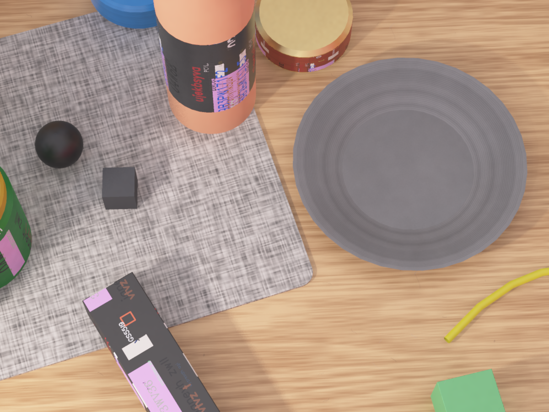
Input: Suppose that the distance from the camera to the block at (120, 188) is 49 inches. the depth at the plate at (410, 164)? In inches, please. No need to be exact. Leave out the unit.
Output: 51
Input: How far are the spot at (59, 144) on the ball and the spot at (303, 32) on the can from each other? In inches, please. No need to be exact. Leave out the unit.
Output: 11
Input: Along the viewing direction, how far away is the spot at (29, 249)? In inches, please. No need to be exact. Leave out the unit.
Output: 49
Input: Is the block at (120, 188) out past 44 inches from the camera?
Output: yes
